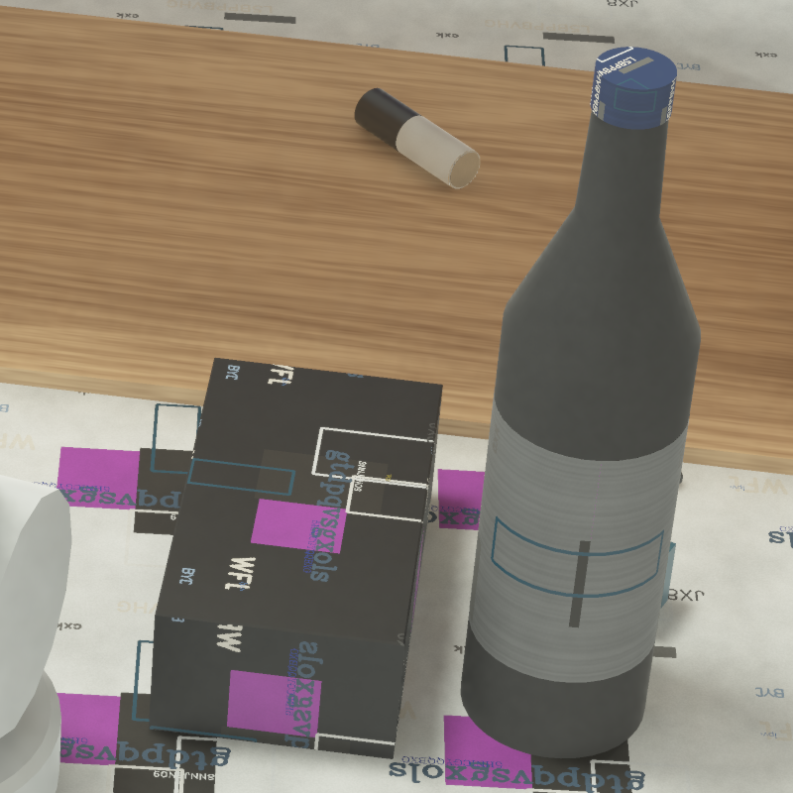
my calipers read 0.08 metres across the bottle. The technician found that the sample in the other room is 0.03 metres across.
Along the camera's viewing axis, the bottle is 1.57 metres out.
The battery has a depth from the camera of 2.02 metres.
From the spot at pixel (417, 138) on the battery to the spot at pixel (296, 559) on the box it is 0.41 metres.
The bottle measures 0.08 metres across.
